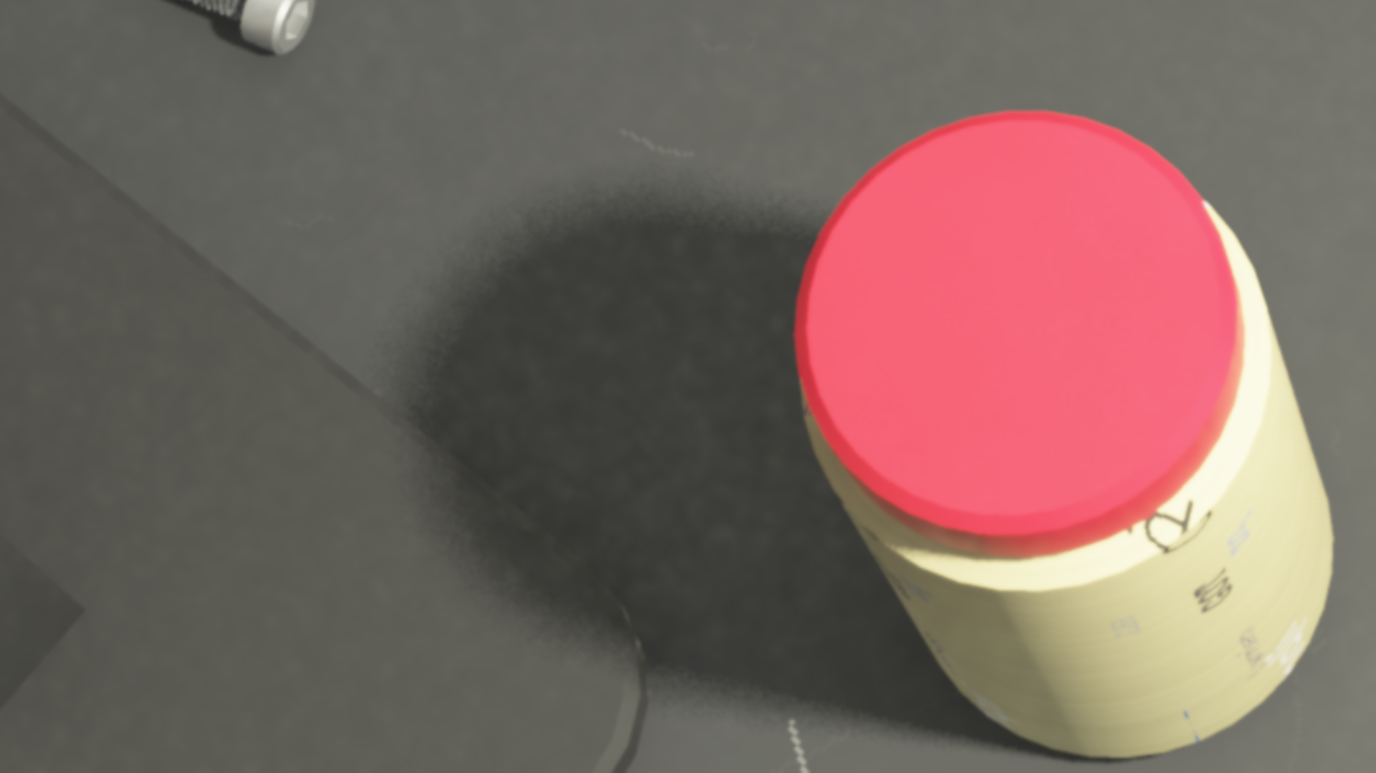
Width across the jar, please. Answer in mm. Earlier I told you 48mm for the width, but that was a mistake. 62
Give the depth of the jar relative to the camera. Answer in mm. 717
